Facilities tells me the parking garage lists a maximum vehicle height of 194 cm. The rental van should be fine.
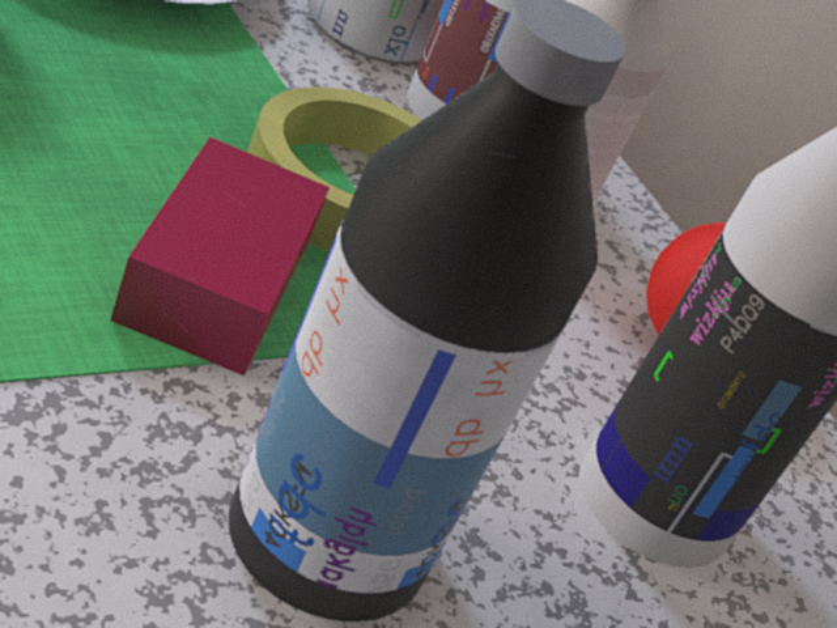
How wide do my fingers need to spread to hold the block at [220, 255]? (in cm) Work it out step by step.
Depth ≈ 50.0 cm
Endpoints: (150, 224), (289, 283)
Apparent size = √((289 - 150)² + (283 - 224)²) = 151 px
Focal length ≈ 1380 px
Physical size = depth · apparent size / focal length = 50.0 · 151 / 1380 = 5.5 cm
